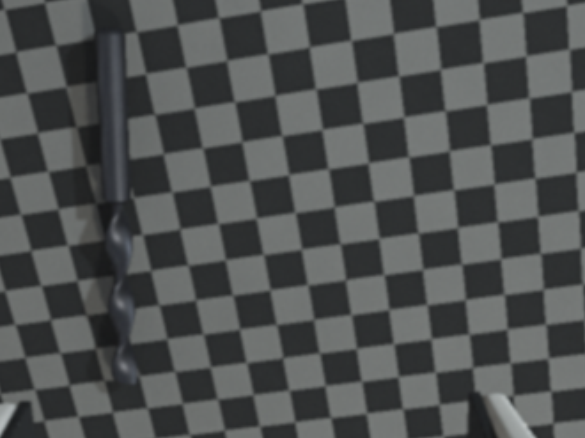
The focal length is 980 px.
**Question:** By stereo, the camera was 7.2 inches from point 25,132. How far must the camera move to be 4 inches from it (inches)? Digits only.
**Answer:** 3.2

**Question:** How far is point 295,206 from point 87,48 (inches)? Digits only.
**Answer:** 1.8

